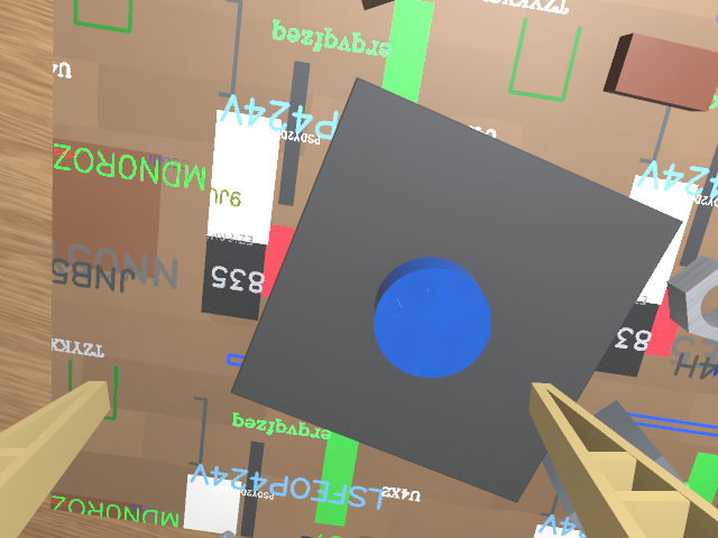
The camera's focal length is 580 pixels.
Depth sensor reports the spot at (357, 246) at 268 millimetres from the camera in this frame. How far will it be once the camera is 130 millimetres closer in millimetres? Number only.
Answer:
138
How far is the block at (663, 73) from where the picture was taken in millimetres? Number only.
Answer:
260
